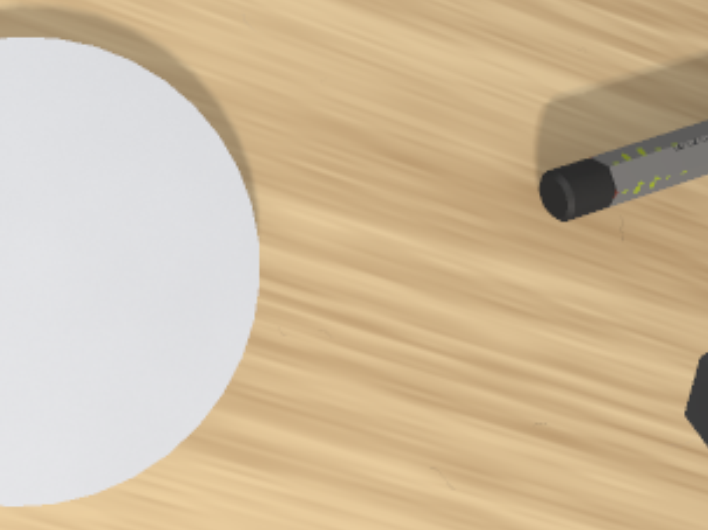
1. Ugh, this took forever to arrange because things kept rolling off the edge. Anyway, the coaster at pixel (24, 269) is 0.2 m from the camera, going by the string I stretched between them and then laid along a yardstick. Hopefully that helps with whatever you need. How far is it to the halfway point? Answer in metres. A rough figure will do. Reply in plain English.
That comes to 0.1 m.
